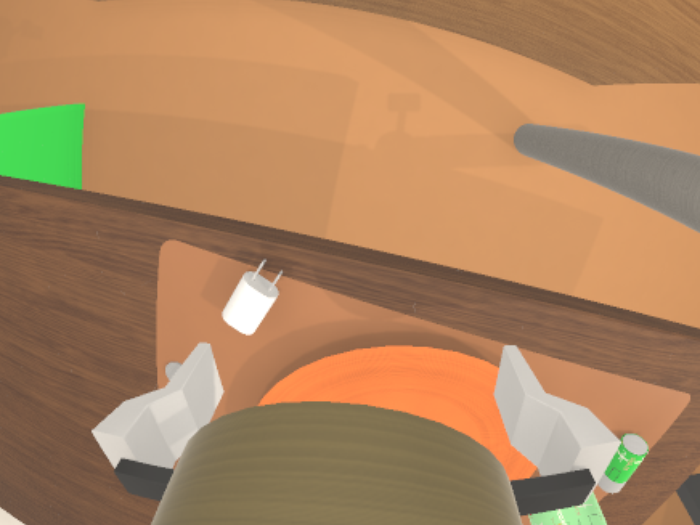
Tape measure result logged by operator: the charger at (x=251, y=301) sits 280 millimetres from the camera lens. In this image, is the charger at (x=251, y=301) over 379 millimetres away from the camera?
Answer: No.
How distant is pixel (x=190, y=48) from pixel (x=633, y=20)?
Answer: 1220 millimetres.
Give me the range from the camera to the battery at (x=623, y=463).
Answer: 312 millimetres.
